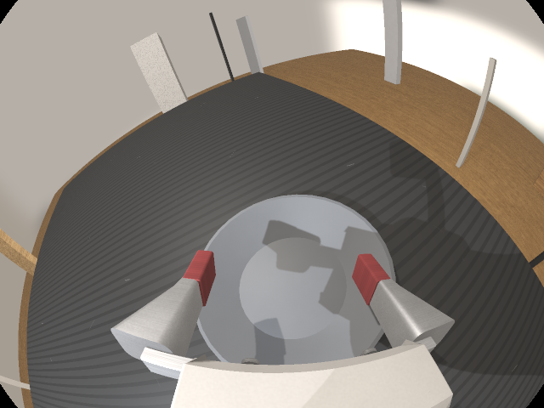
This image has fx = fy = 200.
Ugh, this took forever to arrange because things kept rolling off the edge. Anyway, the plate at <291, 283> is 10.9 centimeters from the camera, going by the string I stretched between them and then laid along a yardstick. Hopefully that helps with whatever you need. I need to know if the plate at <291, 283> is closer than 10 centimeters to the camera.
No.
